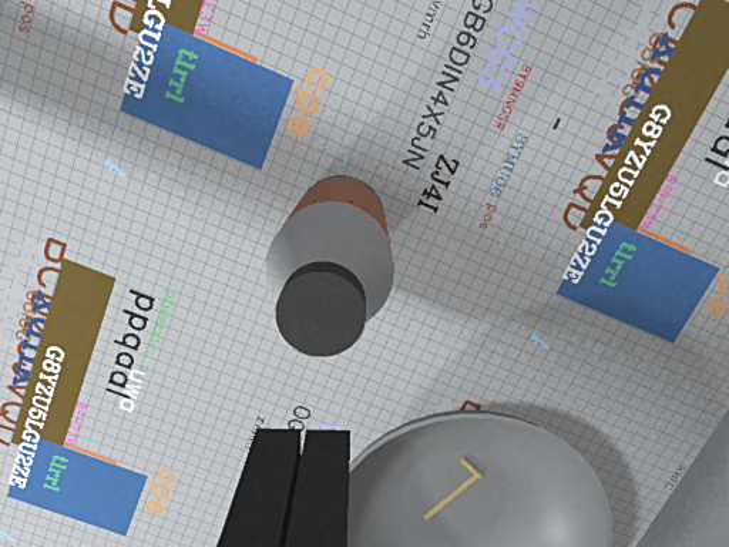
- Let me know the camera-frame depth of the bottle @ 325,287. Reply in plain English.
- Maybe 18.5 centimeters.
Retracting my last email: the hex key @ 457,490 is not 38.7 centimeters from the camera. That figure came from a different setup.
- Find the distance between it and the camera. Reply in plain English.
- Roughly 39.4 centimeters.
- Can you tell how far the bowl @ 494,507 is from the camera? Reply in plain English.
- Roughly 40.2 centimeters from the viewpoint.
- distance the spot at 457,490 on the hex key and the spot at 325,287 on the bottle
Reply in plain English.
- roughly 26.6 centimeters
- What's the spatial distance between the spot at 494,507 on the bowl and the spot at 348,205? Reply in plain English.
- Around 27 centimeters, point to point.
